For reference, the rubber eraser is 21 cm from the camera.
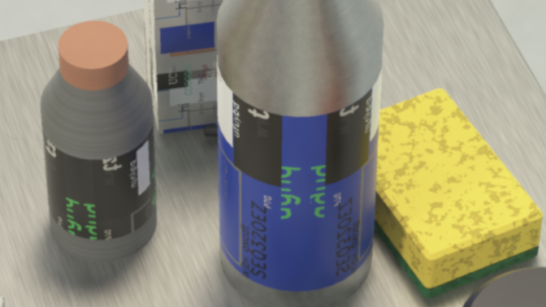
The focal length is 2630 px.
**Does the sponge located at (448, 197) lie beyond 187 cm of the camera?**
No.

